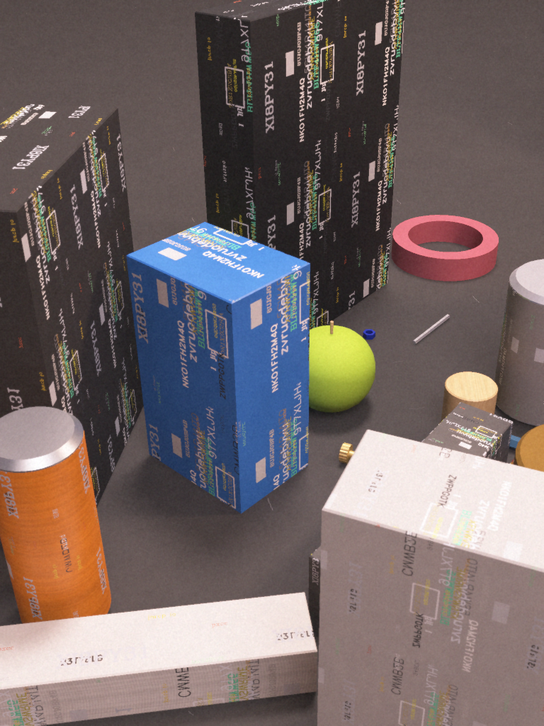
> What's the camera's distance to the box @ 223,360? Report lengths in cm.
53.4
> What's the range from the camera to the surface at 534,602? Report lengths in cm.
30.7
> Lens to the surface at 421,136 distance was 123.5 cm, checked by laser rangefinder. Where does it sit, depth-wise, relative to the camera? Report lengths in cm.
123.5
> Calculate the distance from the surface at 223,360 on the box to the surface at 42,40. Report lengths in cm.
144.9
